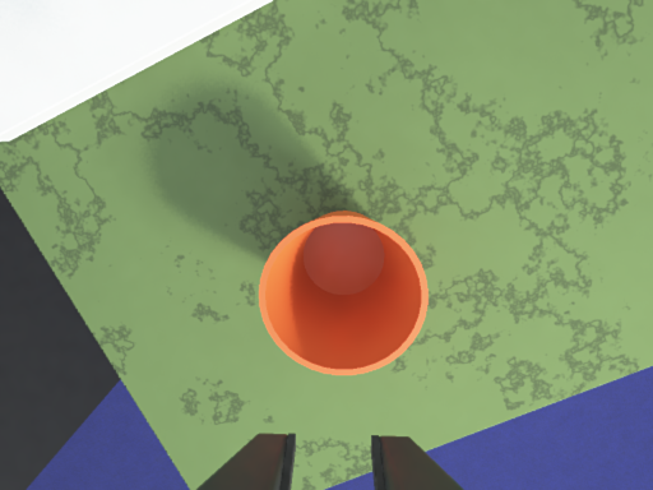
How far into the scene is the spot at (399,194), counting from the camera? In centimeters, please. 29.8
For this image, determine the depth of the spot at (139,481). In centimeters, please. 145.5
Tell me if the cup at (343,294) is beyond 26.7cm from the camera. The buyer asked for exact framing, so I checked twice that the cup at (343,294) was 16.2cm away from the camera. no
